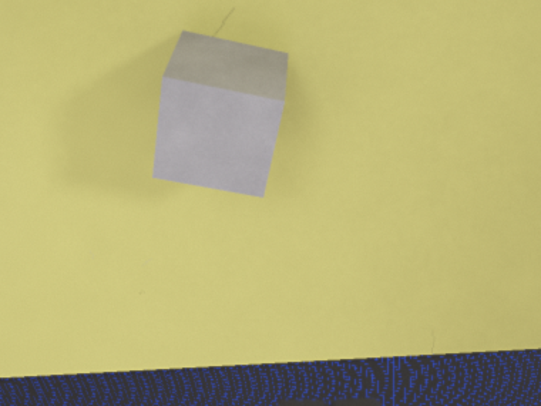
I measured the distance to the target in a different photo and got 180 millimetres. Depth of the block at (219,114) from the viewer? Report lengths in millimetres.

About 208 mm

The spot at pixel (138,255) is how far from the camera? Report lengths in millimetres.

About 295 mm

